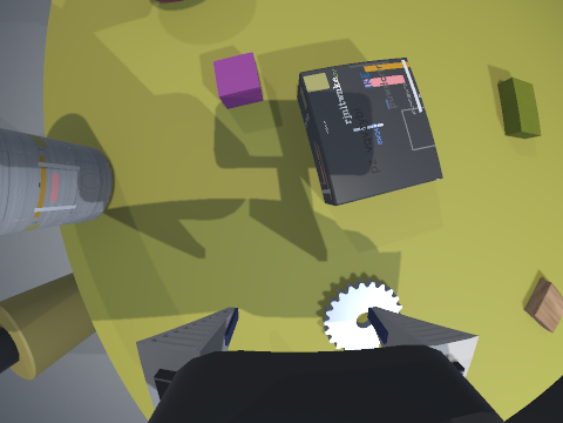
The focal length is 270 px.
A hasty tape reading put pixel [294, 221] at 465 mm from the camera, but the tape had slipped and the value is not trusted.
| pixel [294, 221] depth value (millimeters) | 164 |
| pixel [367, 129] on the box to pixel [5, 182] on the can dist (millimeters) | 167 |
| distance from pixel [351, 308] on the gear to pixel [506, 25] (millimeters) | 286 |
